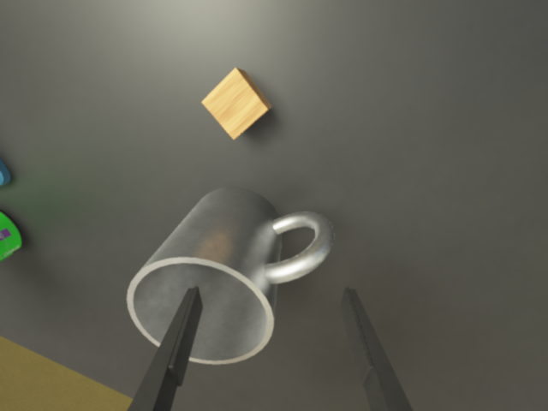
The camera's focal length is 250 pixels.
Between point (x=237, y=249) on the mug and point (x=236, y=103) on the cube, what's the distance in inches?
3
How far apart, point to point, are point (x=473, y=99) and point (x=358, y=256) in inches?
4.9
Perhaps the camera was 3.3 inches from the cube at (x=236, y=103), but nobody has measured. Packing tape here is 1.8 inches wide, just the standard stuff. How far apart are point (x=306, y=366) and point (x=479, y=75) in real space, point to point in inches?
11.2
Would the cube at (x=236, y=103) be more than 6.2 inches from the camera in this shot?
no
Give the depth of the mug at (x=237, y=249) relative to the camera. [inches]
4.6
